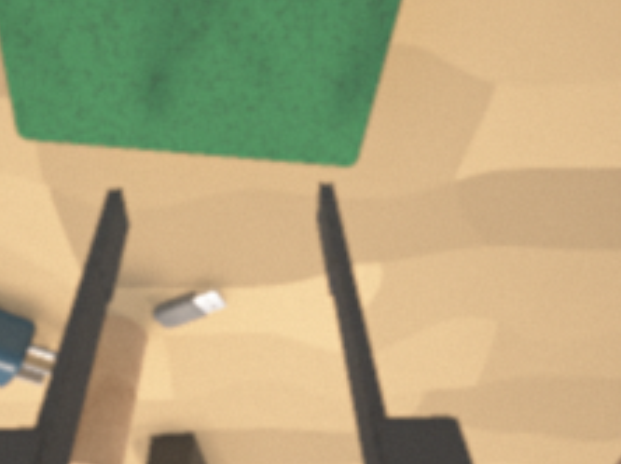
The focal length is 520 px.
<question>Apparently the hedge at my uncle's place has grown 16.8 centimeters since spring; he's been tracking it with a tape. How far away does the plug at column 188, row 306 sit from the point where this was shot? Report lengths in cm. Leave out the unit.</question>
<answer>26</answer>
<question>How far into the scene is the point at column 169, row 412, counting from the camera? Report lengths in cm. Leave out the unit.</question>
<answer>34.5</answer>
